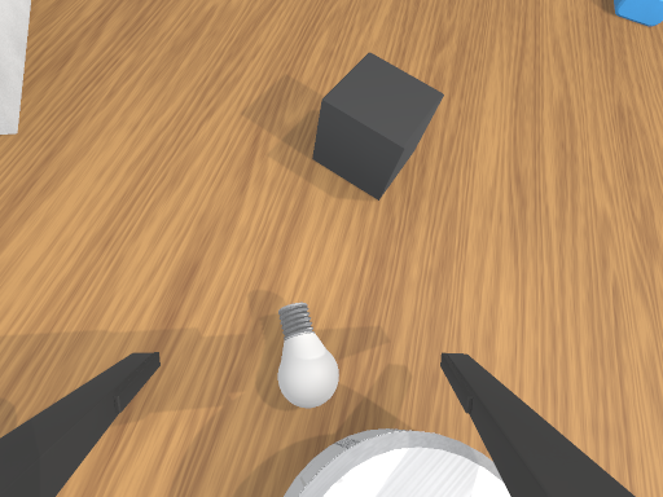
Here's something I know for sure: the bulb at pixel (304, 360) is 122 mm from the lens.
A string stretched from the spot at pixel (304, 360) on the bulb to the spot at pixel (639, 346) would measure 159 mm.
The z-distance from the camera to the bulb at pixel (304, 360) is 122 mm.
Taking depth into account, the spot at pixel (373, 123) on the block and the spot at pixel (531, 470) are 124 mm apart.
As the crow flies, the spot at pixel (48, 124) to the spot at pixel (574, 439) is 270 mm.
